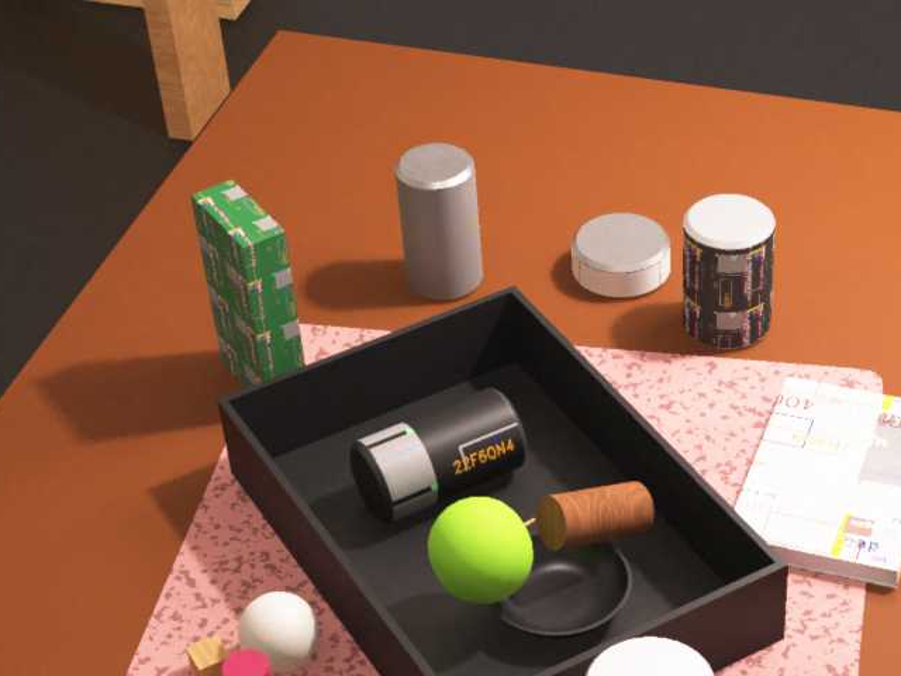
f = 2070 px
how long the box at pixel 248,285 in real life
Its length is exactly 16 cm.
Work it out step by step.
Physical size ≈ 16.0 cm (as stated)
Answer: 16.0 cm
